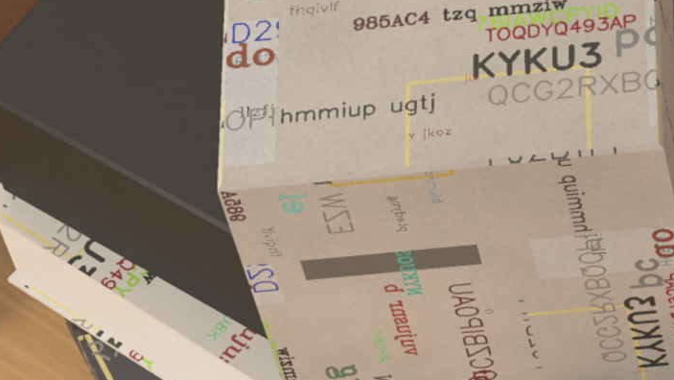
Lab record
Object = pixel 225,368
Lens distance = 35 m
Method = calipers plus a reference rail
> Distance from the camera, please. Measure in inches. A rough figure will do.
About 35 in, going by the photo. Is 35 m a typo?
